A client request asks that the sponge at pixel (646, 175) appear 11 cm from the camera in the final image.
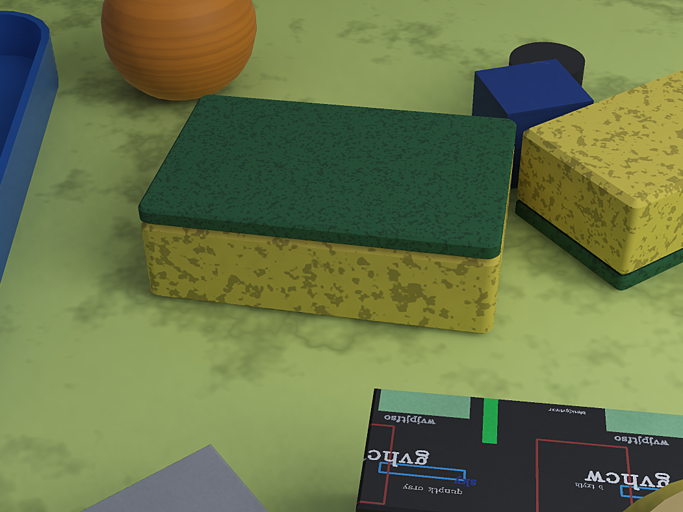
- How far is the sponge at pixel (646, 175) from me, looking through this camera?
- 36 cm.
